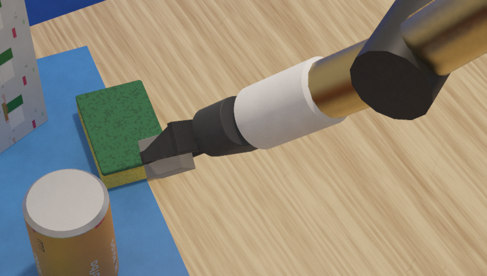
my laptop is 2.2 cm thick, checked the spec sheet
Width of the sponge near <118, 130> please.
7.3 cm

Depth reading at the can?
86.4 cm

